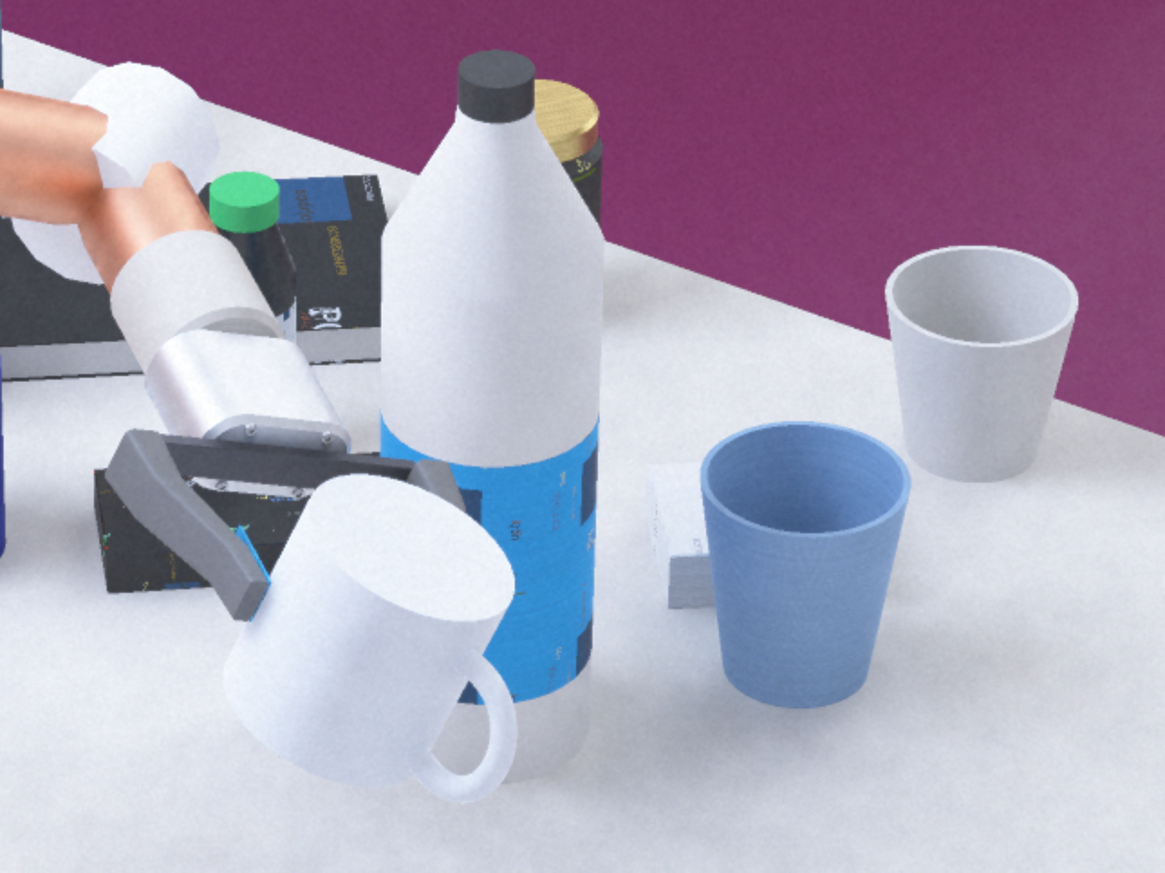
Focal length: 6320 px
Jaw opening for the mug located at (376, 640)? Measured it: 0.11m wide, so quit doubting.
0.11m

